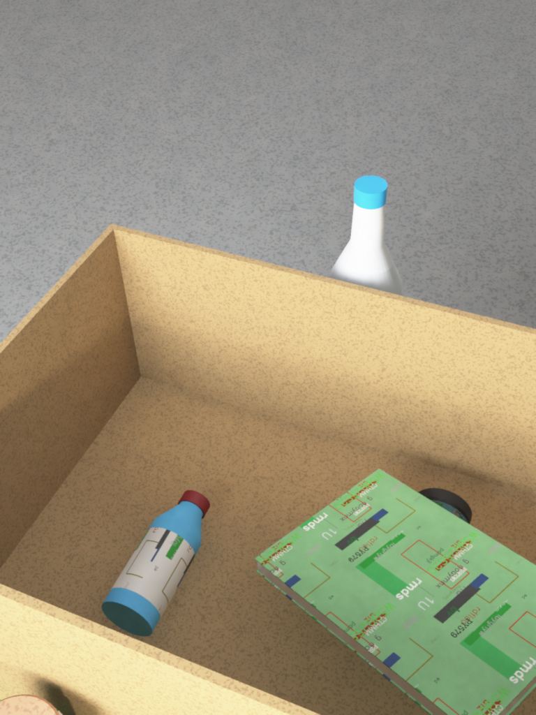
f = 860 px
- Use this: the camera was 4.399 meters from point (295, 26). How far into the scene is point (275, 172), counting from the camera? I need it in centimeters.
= 344.2
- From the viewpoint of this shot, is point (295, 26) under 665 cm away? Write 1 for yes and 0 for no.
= 1
